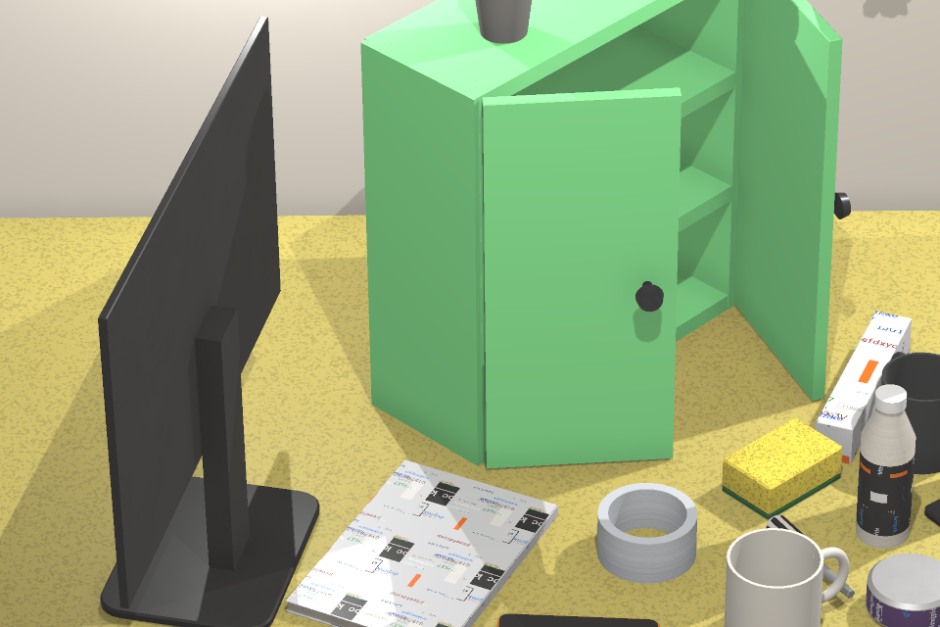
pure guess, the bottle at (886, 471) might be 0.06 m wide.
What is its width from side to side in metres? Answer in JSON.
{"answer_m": 0.05}

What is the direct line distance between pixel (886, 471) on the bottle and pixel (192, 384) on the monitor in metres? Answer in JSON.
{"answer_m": 0.67}

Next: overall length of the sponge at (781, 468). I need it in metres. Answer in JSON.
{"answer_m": 0.11}

